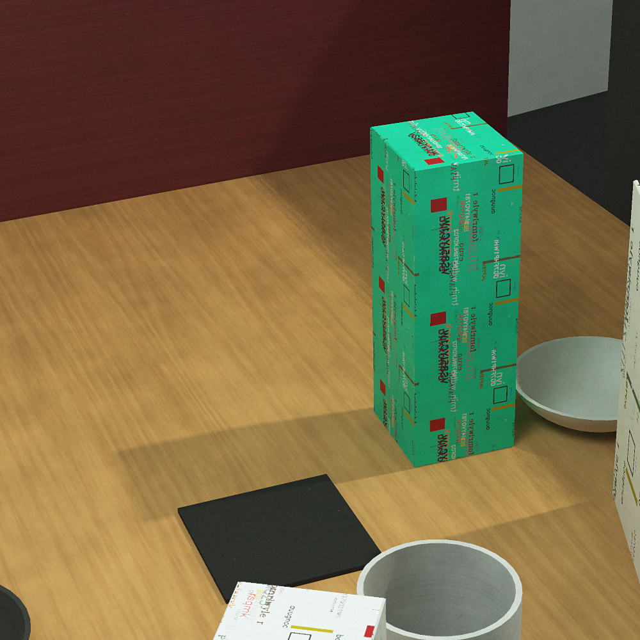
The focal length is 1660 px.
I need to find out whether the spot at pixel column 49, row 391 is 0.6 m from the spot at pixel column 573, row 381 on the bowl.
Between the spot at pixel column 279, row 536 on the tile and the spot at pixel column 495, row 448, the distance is 0.16 m.
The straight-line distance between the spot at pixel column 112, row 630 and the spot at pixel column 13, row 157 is 0.57 m.
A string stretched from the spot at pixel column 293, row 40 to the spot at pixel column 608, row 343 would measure 0.45 m.
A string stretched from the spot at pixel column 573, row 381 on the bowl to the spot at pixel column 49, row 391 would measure 0.36 m.
